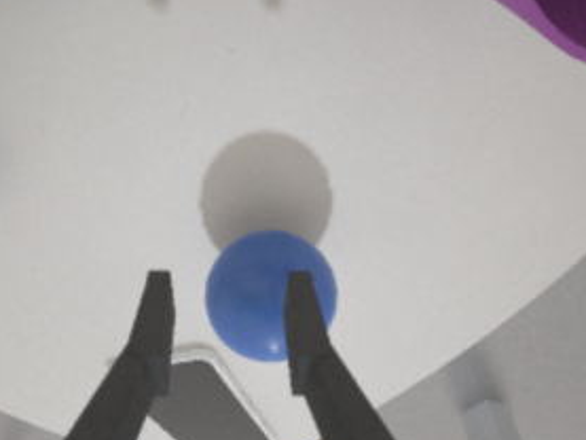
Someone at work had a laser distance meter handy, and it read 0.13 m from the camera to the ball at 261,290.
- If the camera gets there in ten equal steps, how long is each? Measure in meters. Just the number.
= 0.013
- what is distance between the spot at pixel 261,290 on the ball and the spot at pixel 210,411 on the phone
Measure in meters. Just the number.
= 0.139
